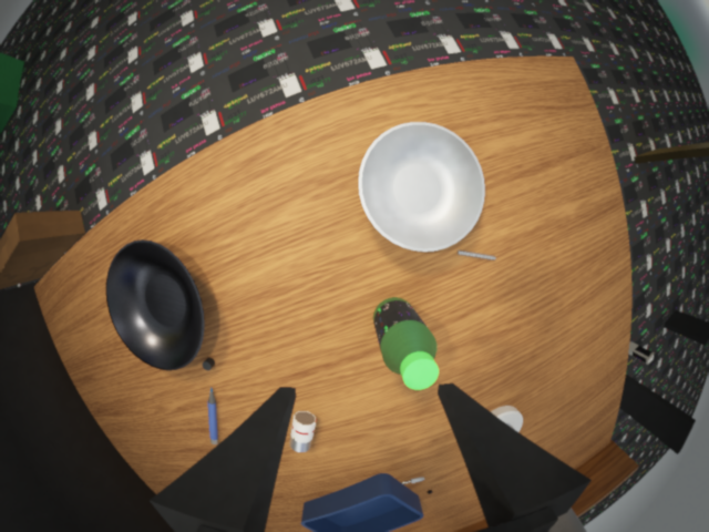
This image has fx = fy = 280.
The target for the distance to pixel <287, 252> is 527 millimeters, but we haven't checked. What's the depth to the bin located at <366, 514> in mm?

421

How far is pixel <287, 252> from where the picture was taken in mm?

335

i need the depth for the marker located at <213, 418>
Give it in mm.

360

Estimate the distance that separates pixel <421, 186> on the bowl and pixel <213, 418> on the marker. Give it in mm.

460

